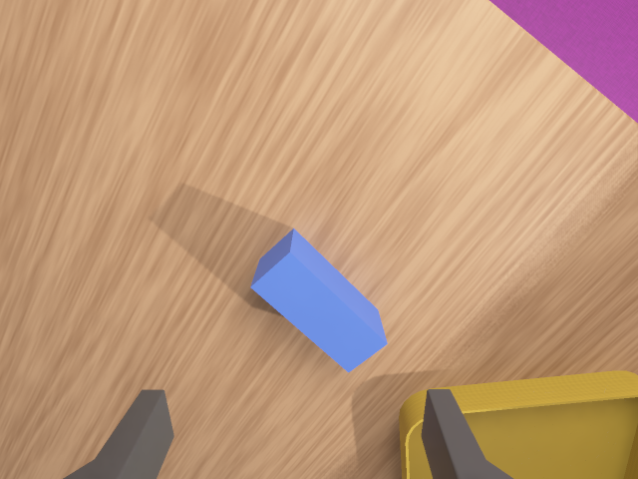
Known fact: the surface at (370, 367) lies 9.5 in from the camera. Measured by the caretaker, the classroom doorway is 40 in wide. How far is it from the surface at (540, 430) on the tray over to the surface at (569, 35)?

It comes to 29.9 in.

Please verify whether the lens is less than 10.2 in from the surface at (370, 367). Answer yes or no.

yes

